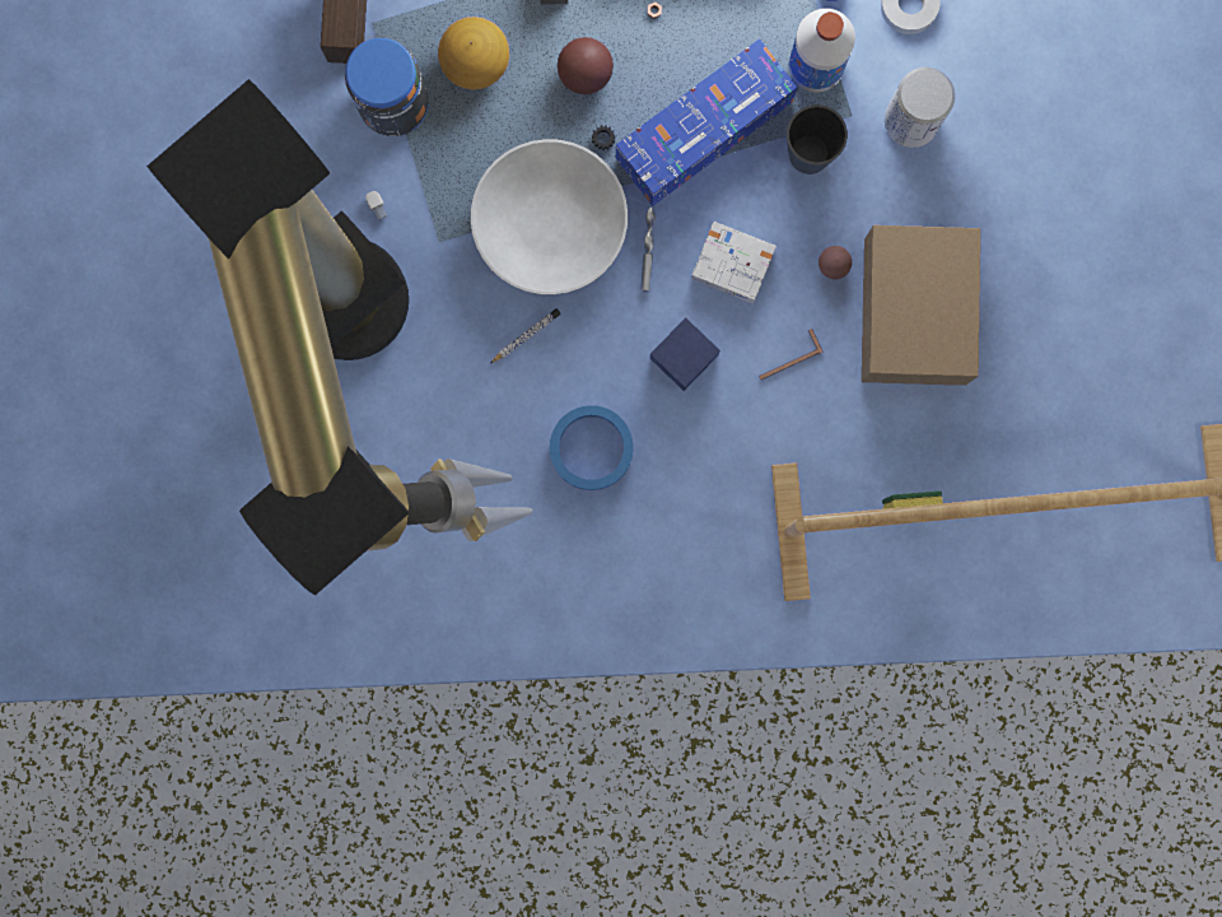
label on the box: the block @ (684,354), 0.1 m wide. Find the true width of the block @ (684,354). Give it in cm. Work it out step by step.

Real size = 10.0 cm, as given
Answer: 10.0 cm
